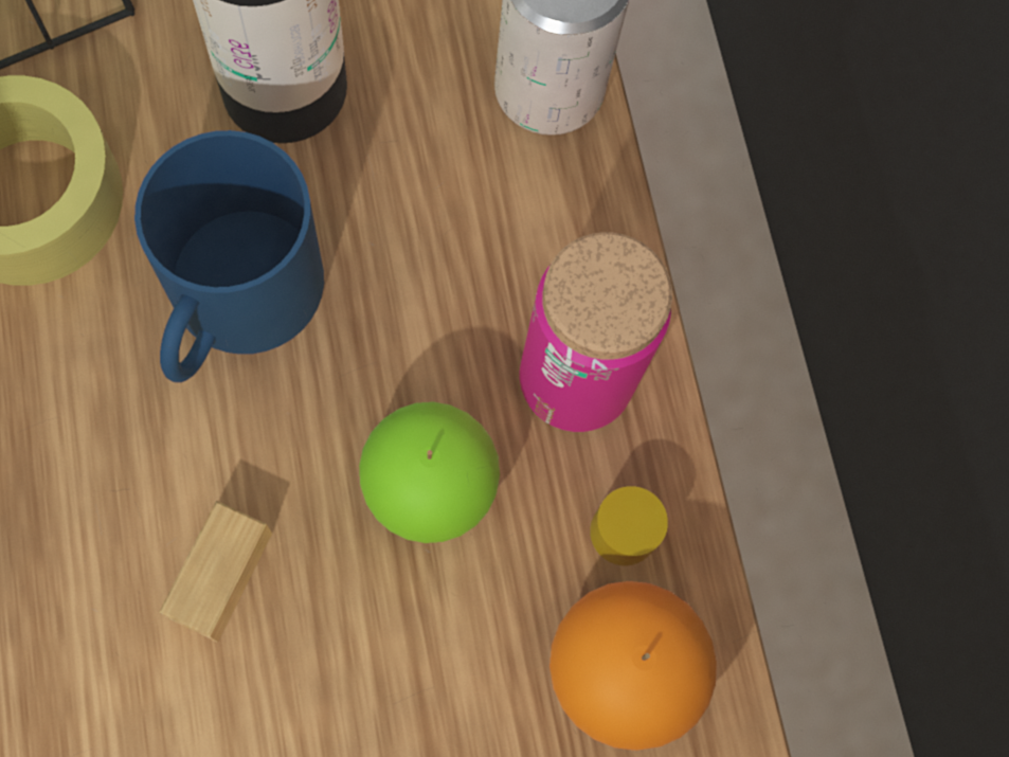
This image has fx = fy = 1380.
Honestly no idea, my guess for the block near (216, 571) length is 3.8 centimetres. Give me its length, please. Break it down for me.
Distance ~ 71.3 cm
Endpoints: (188, 626), (244, 514)
Span in the image = sqrt((244 - 188)**2 + (626 - 514)**2) = 125 px
True span = distance * span in the image / focal length = 71.3 * 125 / 1380 = 6.5 cm
